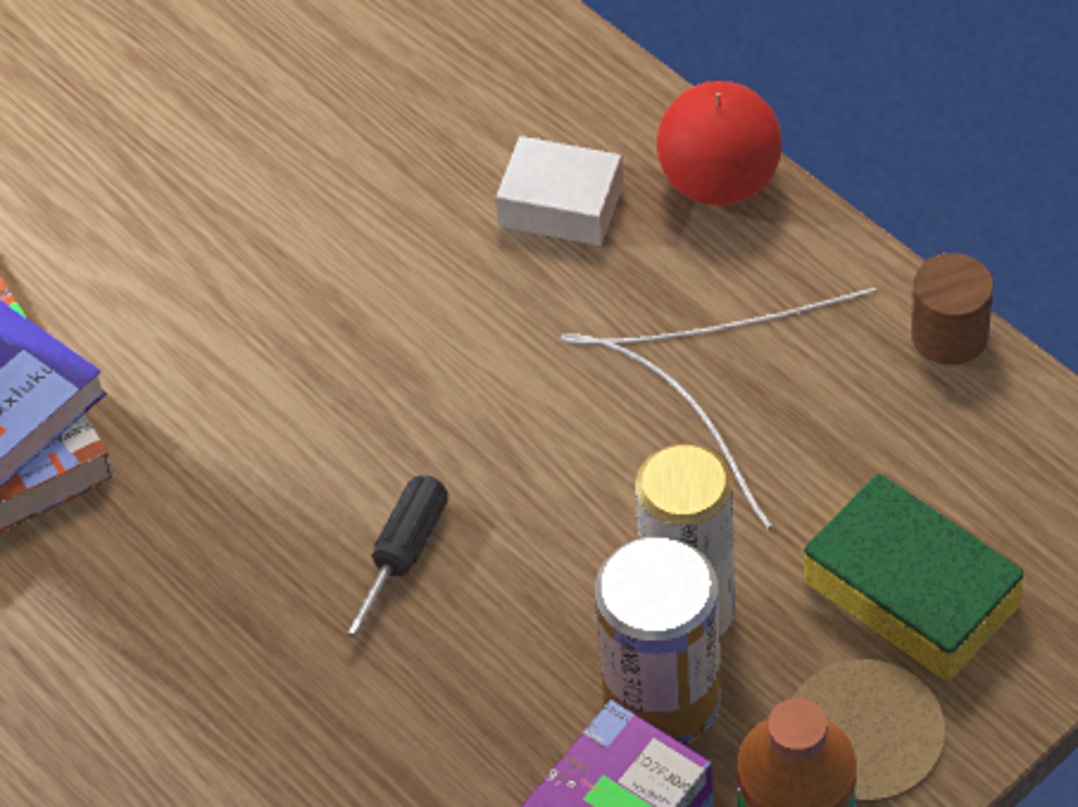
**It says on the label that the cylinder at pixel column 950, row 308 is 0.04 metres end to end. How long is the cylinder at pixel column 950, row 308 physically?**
0.04 metres

